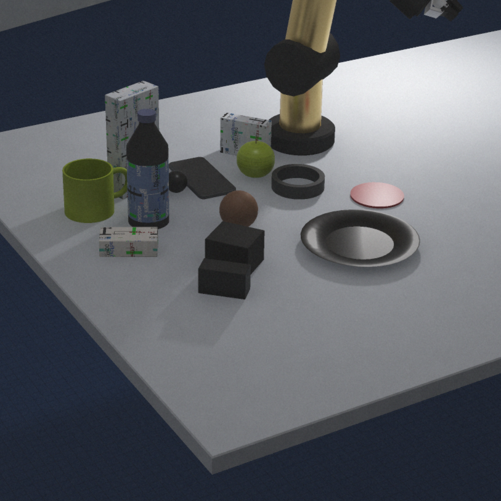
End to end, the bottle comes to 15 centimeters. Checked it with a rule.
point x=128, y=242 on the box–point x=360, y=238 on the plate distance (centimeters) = 29
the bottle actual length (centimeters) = 15
